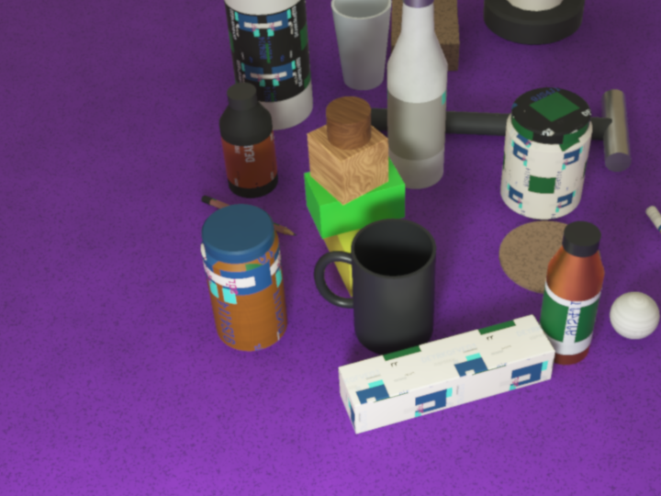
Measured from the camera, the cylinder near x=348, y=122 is 932 millimetres away.
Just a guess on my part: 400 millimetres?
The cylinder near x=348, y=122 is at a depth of 932 millimetres.
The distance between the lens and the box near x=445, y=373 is 903 millimetres.
